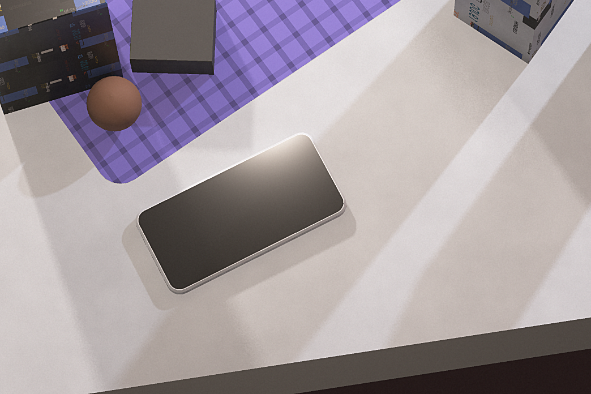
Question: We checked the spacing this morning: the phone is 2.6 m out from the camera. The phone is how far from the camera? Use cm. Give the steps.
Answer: Depth = 260.0 cm (given)
No estimate is needed, so the answer is 260.0 cm.
